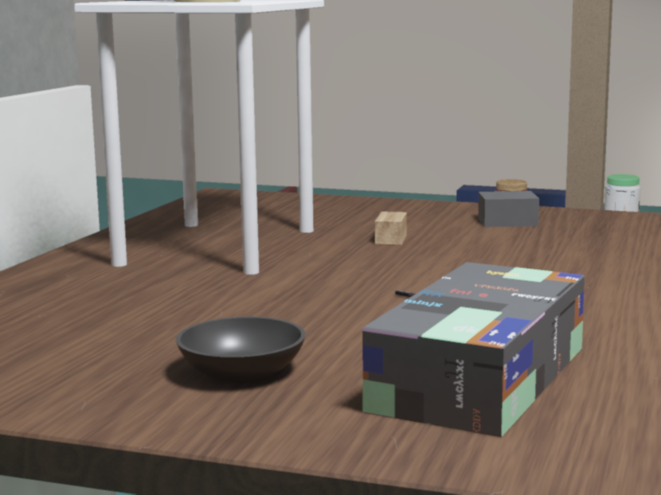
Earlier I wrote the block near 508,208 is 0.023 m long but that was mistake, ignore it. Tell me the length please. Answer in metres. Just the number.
0.064

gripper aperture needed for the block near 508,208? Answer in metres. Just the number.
0.04

